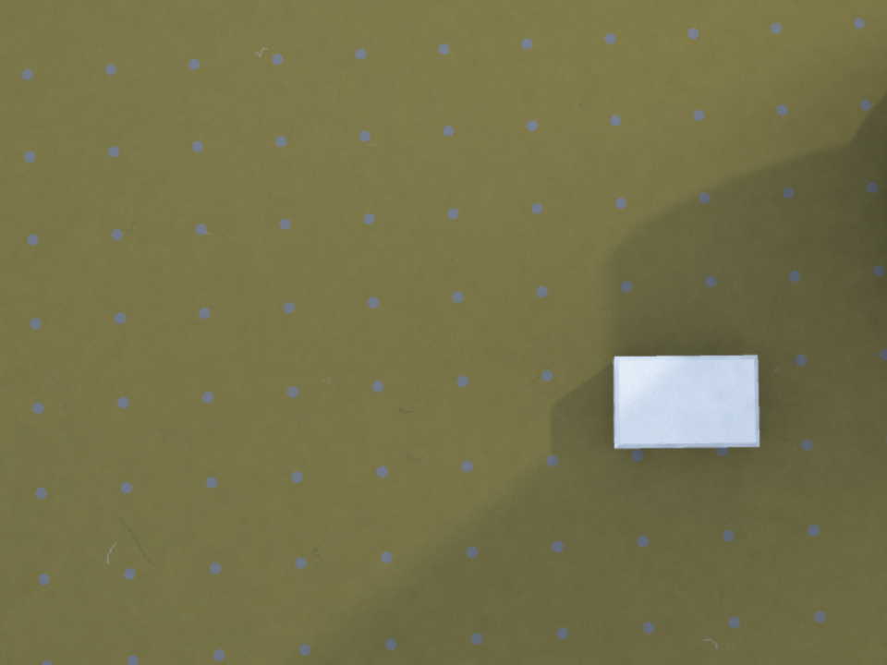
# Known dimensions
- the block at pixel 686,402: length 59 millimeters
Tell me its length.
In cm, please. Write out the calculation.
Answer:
True span ~ 5.9 cm (from the question)
There's nothing to calculate: the length is 5.9 cm.
